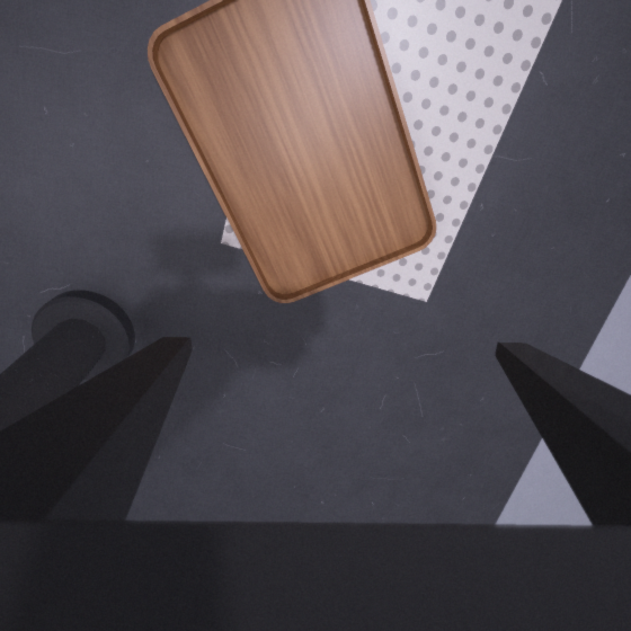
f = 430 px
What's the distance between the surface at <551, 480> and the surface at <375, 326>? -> 135.7 cm.
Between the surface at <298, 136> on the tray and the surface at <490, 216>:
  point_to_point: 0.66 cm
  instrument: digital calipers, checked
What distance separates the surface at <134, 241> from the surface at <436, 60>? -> 29.7 cm.
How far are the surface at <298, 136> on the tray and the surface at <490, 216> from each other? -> 0.66 cm can't be right. It looks like about 18.7 cm.
